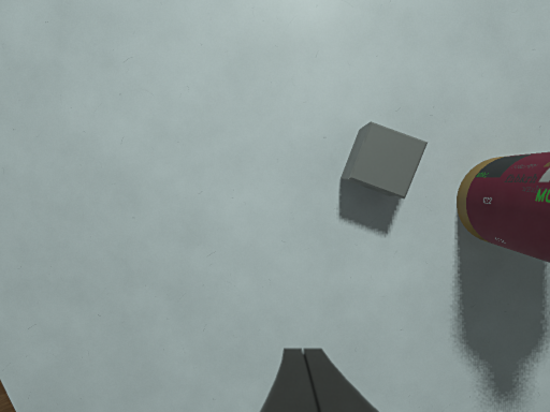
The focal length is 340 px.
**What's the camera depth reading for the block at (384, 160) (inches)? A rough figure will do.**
9 inches

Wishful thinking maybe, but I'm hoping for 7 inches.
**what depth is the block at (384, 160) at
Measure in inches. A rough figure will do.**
9 inches

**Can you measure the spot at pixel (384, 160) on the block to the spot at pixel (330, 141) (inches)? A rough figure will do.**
2 inches

